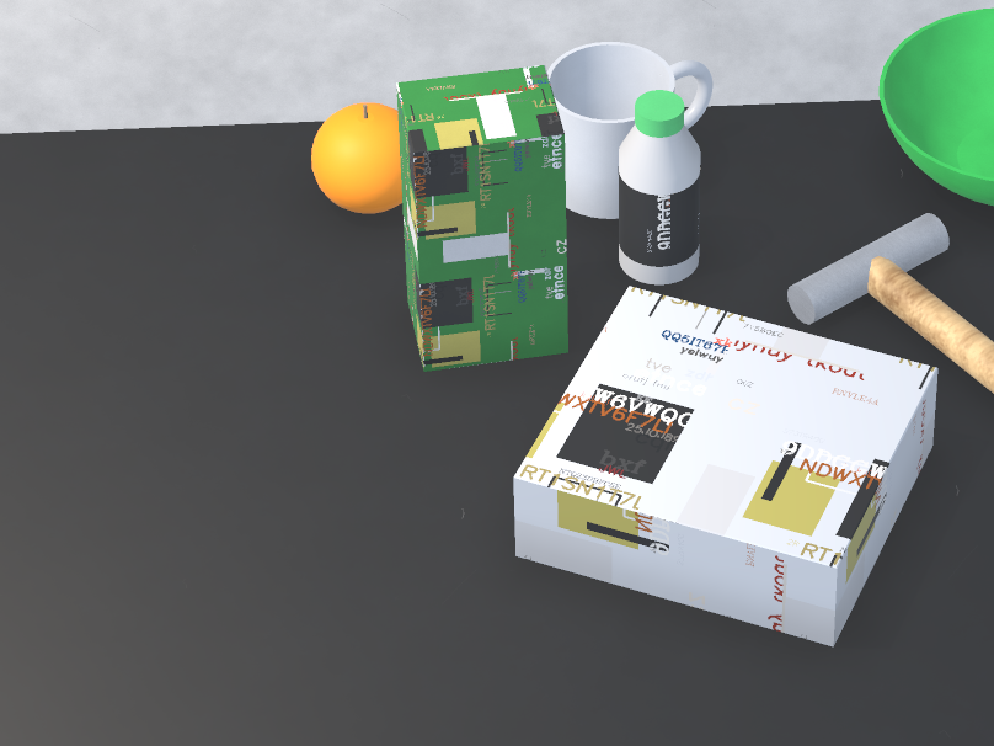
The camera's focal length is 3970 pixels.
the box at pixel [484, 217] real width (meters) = 0.1
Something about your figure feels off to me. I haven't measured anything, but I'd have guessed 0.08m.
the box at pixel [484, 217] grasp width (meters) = 0.1
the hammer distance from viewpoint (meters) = 2.39
